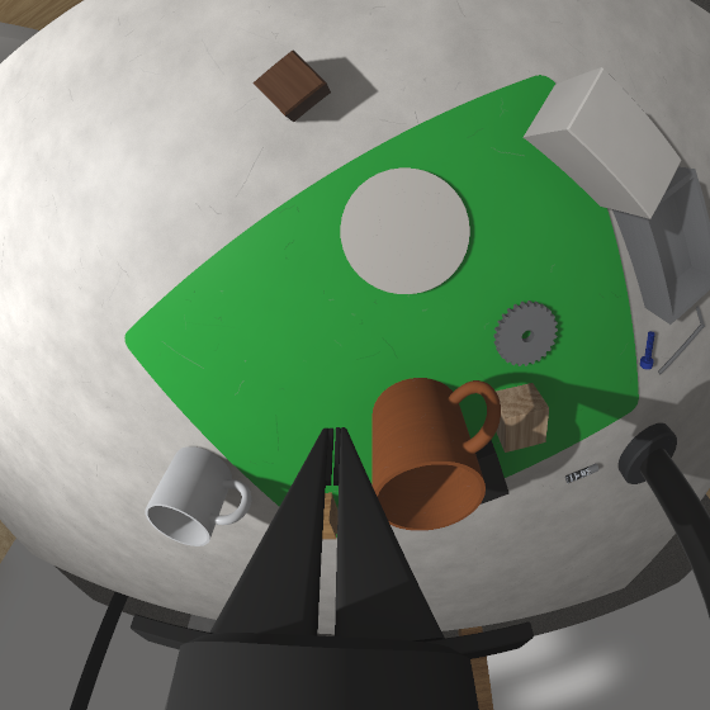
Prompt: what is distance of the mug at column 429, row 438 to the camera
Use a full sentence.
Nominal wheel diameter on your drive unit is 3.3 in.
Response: The scene depth at the mug at column 429, row 438 is 8.8 in.

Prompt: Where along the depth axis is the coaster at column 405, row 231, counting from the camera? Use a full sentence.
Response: The scene depth at the coaster at column 405, row 231 is 9.1 in.

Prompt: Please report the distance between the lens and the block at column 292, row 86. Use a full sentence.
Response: The block at column 292, row 86 has a depth from the camera of 6.5 in.

